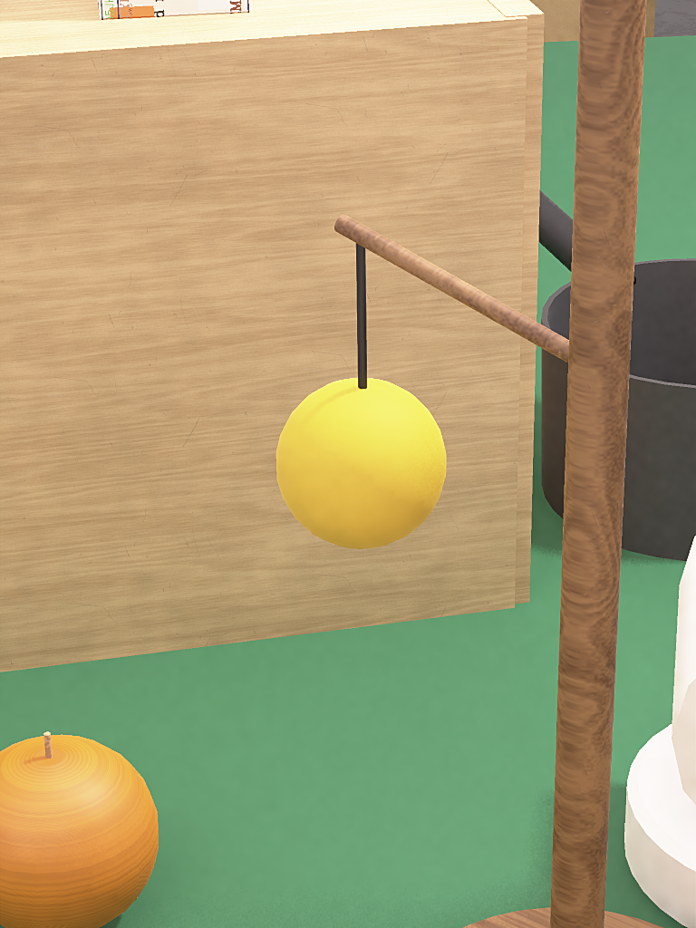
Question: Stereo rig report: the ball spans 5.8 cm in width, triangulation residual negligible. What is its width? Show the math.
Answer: Actual size ~ 5.8 cm (as stated)
So the width is 5.8 cm.
